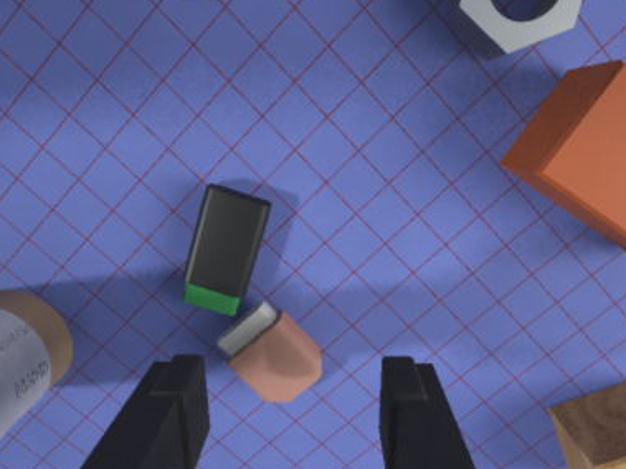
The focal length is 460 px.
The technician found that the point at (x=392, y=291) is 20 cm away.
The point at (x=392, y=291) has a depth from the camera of 20 cm.
